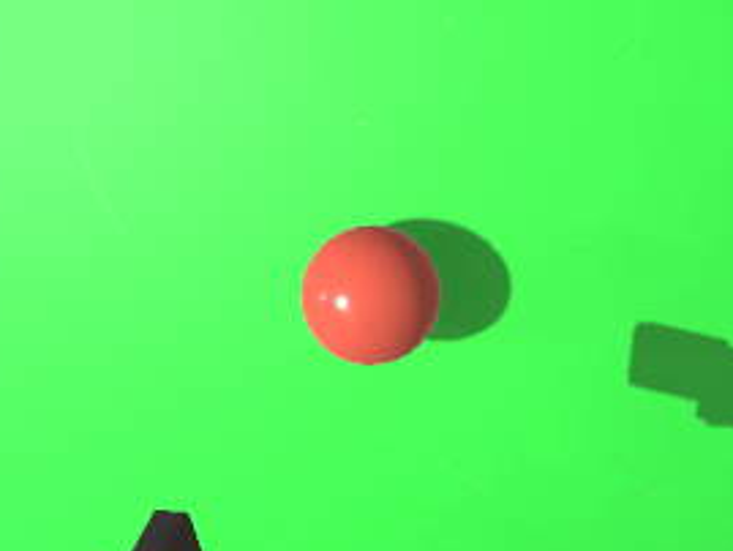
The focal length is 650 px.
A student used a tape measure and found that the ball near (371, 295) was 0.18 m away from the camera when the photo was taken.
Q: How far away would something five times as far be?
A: 0.9 m
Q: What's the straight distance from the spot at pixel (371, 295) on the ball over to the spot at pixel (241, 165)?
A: 0.073 m
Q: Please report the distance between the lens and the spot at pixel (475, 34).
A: 0.19 m
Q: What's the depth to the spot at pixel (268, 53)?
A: 0.203 m
